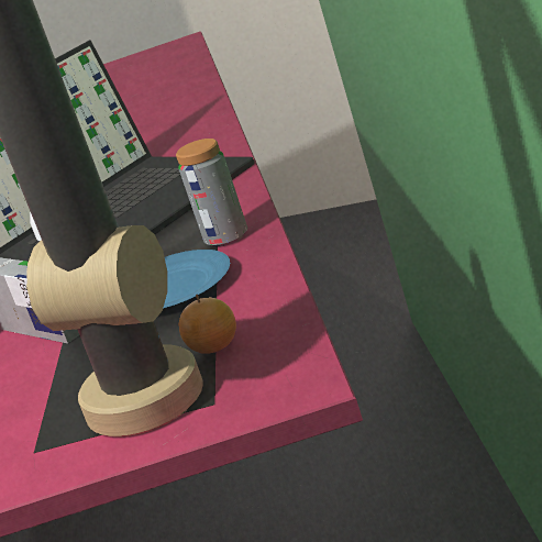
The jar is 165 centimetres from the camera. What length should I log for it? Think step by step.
Depth = 165.0 cm (given)
Edge pixels: (194, 142), (228, 243)
Size in pixels = sqrt((228 - 194)^2 + (243 - 142)^2) = 107 px
Focal length: about 1250 px
Real size = depth * size in pixels / focal length = 165.0 * 107 / 1250 = 14.1 cm
